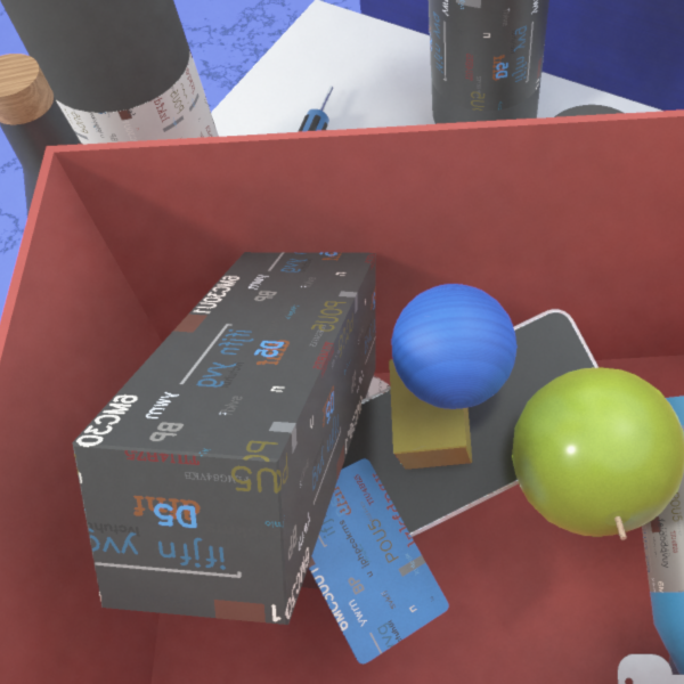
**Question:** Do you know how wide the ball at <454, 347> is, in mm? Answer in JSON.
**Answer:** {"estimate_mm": 54}

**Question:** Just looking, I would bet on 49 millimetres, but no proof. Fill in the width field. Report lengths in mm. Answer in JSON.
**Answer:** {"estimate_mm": 54}

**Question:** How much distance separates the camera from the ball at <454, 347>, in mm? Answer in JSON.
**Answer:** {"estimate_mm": 352}

